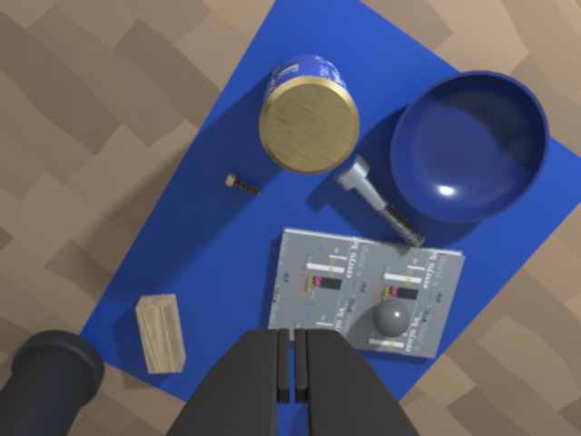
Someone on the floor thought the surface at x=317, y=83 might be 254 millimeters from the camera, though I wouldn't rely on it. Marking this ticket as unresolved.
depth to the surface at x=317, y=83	351 millimeters
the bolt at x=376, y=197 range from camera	486 millimeters
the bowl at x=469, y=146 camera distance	487 millimeters
